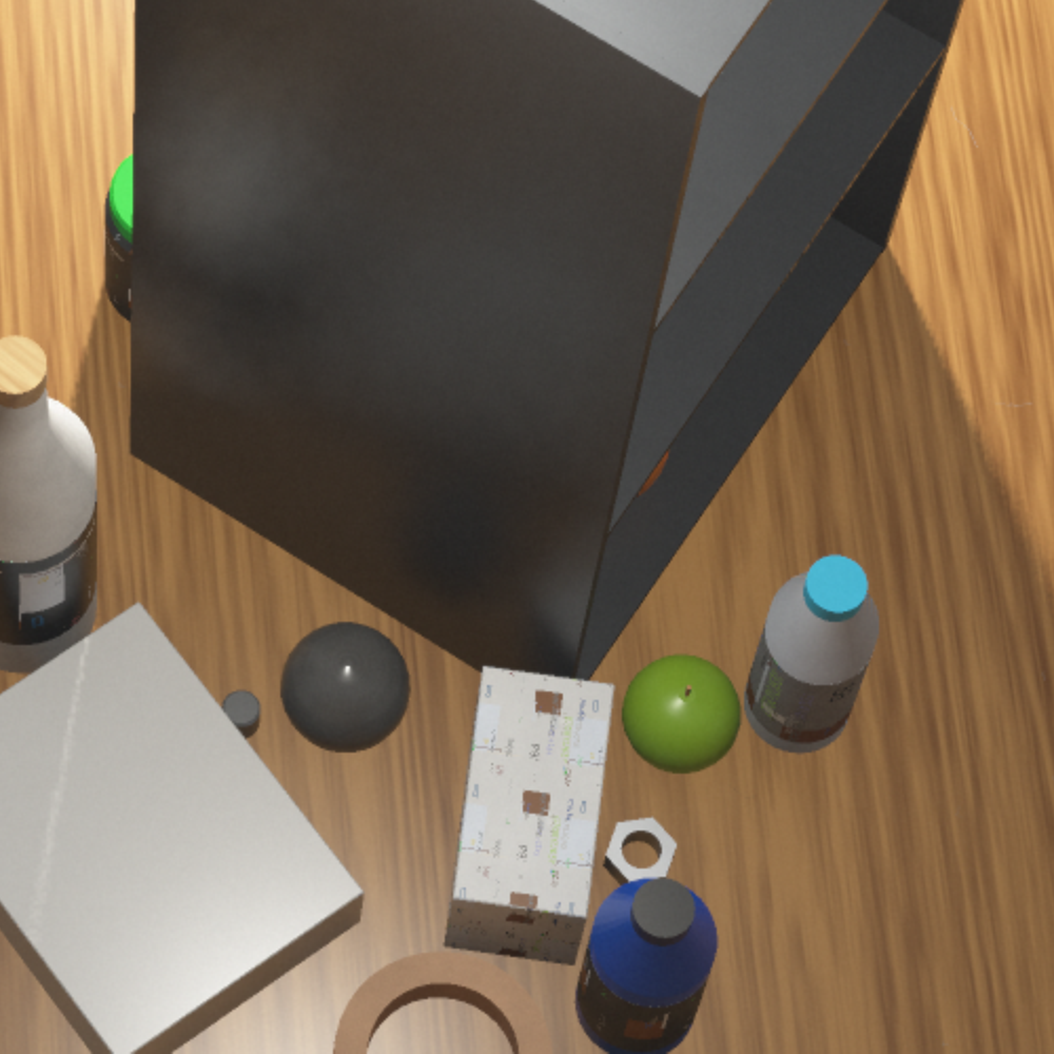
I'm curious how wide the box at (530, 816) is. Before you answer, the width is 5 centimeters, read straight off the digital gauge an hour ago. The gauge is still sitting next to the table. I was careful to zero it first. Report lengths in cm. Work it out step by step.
True size ≈ 5.0 cm (your figure)
There's nothing to calculate: the width is 5.0 cm.
